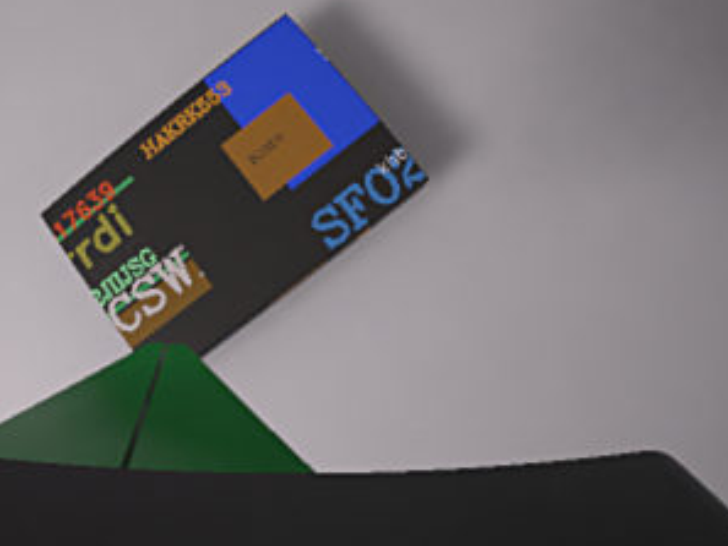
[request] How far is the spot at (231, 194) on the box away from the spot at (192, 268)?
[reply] 0.028m
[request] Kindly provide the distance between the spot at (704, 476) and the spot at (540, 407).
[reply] 0.08m
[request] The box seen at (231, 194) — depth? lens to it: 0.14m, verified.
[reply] 0.14m
